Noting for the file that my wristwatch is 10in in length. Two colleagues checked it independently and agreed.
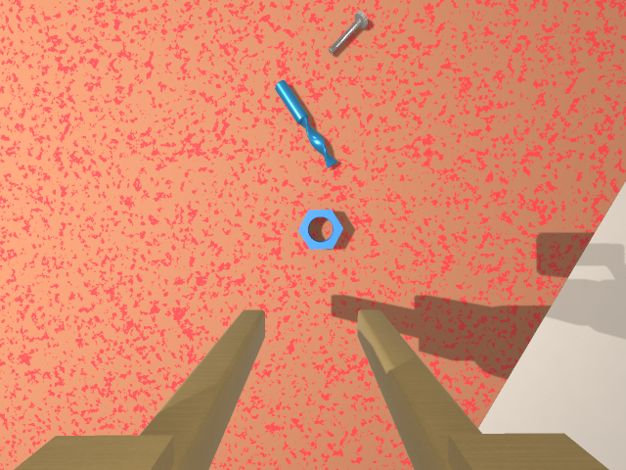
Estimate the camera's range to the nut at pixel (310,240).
Looks like 8.1in.
